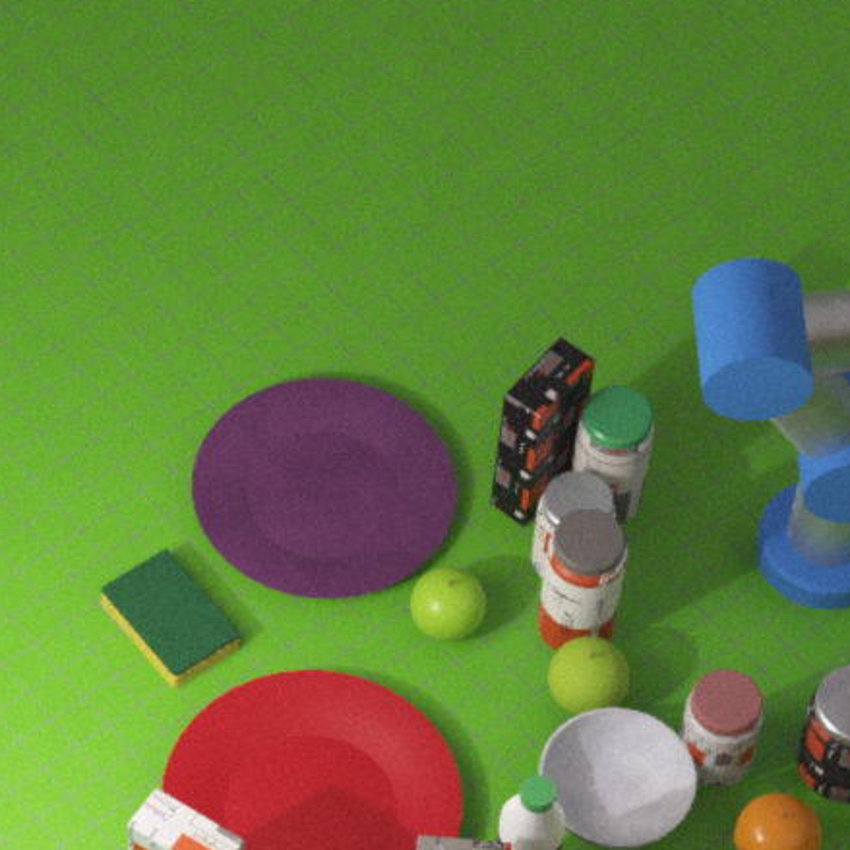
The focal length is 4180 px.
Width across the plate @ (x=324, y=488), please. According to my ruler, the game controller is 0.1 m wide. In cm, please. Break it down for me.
Distance from the camera ≈ 386.5 cm
Edges: (192, 487), (454, 487)
Size in the image = 454 - 192 = 262 px
True size = distance from the camera · size in the image / focal length = 386.5 · 262 / 4180 = 24.2 cm
